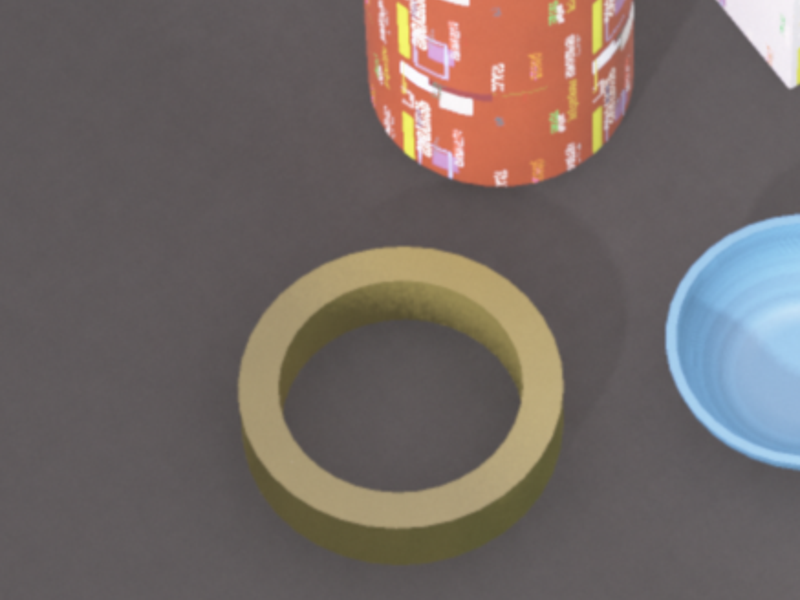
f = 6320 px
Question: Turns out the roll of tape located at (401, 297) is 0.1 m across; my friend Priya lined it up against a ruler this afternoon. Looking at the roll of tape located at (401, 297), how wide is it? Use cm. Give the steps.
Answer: Physical size = 10.0 cm, as given
No estimate is needed, so the answer is 10.0 cm.
